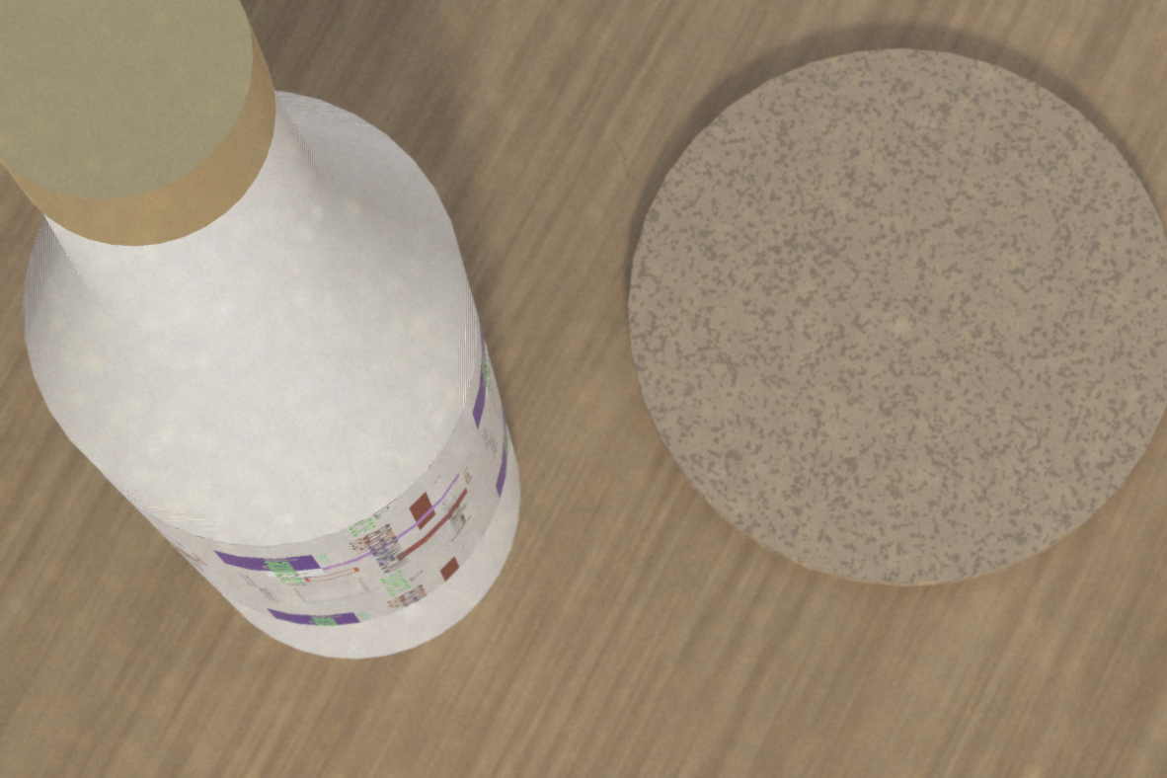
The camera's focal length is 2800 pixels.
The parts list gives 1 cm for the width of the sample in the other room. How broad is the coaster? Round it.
10 cm
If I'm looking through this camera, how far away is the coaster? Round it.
52 cm
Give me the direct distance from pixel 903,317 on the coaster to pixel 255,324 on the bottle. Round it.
20 cm
